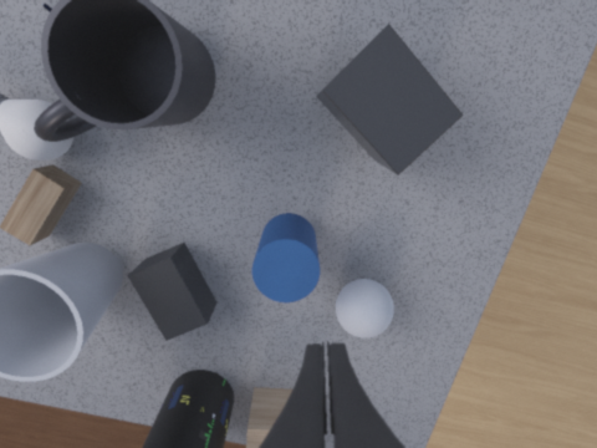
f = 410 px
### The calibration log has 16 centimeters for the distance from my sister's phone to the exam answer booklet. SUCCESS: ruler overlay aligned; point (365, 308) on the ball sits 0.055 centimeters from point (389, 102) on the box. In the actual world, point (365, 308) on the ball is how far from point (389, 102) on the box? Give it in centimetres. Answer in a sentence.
Roughly 14 centimeters. The 0.055 centimeters figure must have the wrong number or unit.

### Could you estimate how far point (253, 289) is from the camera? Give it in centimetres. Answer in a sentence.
I'd estimate 32.3 centimeters.

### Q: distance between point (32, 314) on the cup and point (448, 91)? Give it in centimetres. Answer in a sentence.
My estimate is 32.2 centimeters.

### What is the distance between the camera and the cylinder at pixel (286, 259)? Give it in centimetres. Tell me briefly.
Estimated at 24.7 centimeters.

